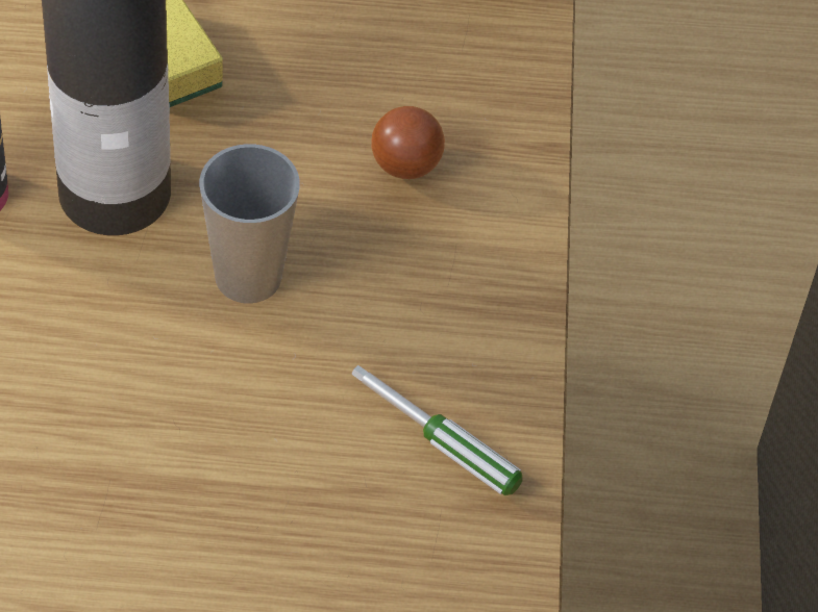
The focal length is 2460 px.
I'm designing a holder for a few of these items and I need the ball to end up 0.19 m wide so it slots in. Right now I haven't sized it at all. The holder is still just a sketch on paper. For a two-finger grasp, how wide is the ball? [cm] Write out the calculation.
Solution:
Depth ≈ 188.6 cm
Endpoints: (371, 142), (444, 142)
Apparent size = 444 - 371 = 73 px
Real size = depth · apparent size / focal length = 188.6 · 73 / 2460 = 5.6 cm
